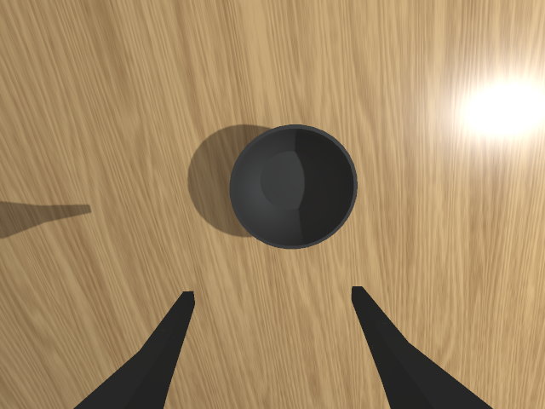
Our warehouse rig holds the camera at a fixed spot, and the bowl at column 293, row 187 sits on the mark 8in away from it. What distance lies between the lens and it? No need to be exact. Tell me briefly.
Depth: 8in.

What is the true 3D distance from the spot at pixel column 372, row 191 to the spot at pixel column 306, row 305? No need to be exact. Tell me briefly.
Straight line: 4in.

